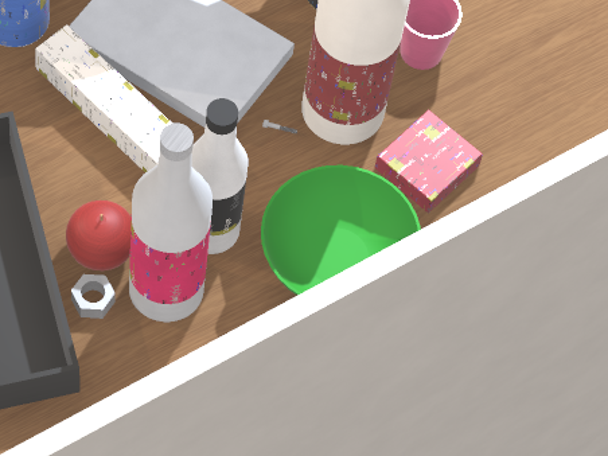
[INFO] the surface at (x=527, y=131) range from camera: 245 centimeters
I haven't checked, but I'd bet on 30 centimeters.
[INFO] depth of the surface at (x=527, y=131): 245 centimeters
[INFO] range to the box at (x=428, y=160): 240 centimeters
